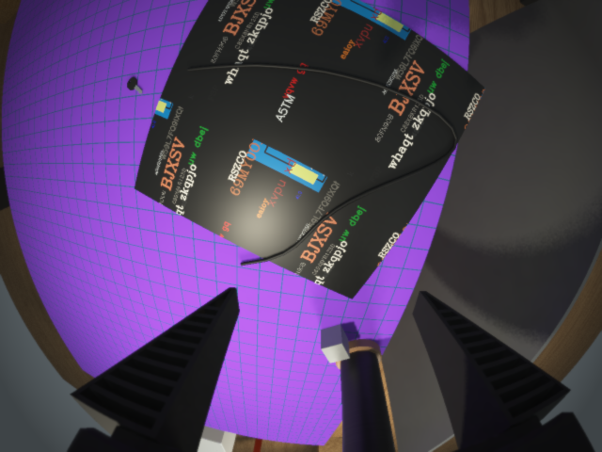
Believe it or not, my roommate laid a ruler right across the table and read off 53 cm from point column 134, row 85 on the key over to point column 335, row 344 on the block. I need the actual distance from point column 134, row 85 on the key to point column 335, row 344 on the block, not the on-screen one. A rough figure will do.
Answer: Straight line: 53 cm.
